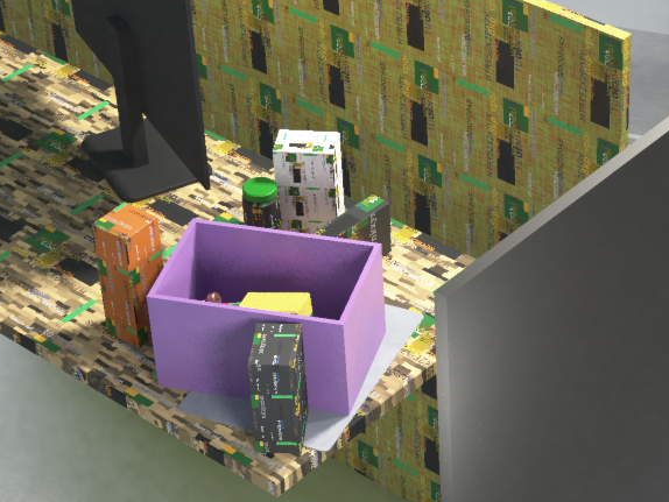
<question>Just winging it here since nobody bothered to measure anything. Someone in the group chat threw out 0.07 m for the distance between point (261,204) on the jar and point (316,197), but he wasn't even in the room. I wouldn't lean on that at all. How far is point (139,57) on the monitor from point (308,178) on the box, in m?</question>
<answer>approx. 0.36 m</answer>
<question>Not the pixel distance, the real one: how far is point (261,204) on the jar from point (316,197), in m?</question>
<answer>approx. 0.1 m</answer>
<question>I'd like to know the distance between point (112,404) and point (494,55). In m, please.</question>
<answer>approx. 1.47 m</answer>
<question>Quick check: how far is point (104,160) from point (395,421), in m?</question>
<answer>approx. 0.87 m</answer>
